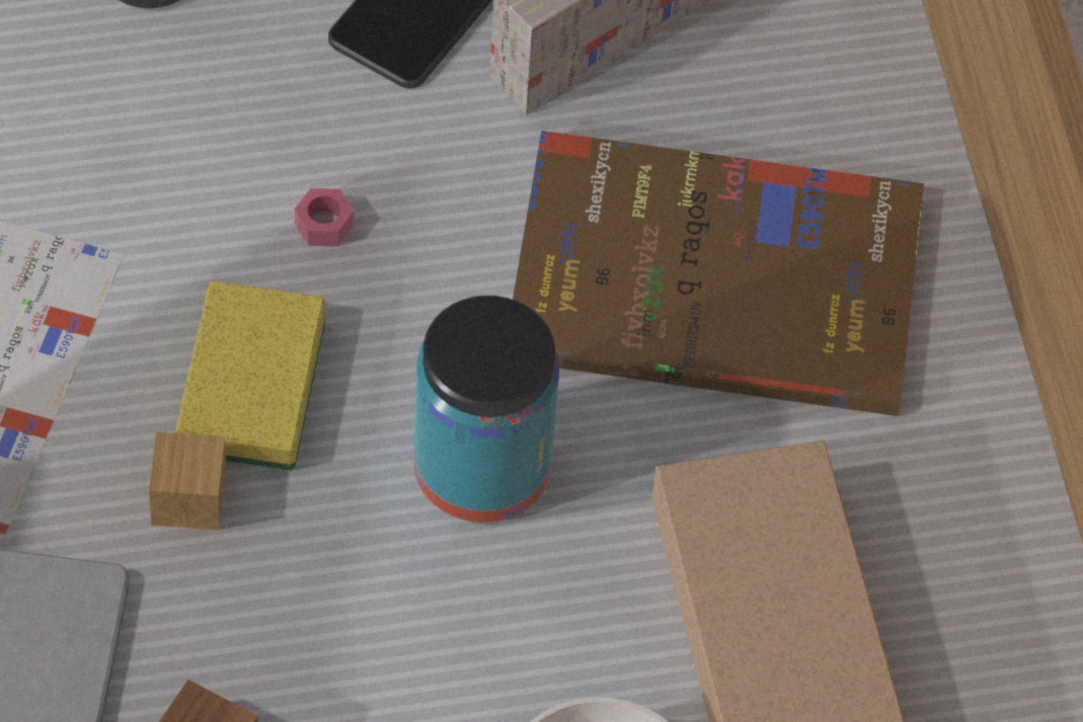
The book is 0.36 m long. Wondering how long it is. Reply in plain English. The longest visible dimension of the book is 0.36 m.
